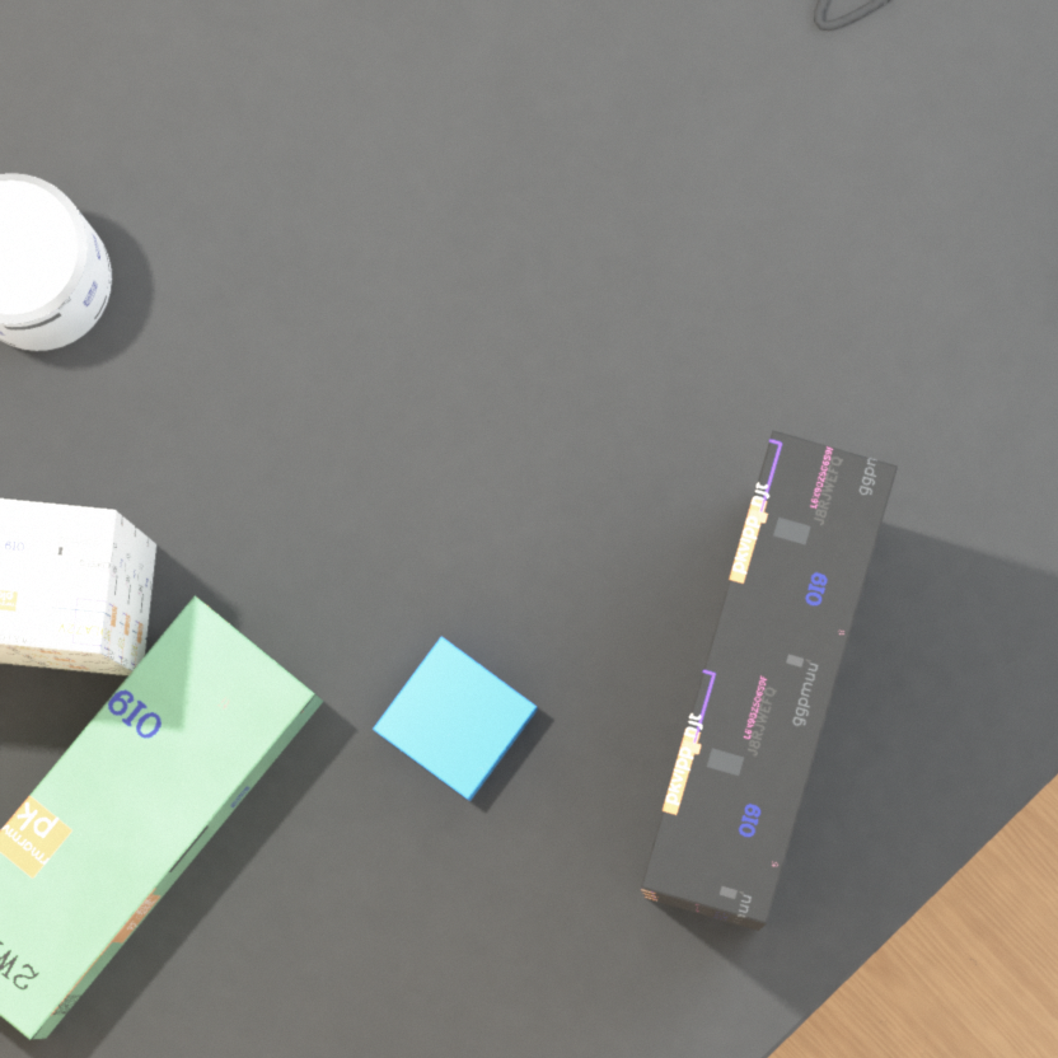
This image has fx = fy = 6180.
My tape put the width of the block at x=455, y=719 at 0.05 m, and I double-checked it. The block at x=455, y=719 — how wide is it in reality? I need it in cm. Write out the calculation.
Real span = 5.0 cm (your figure)
So the width is 5.0 cm.
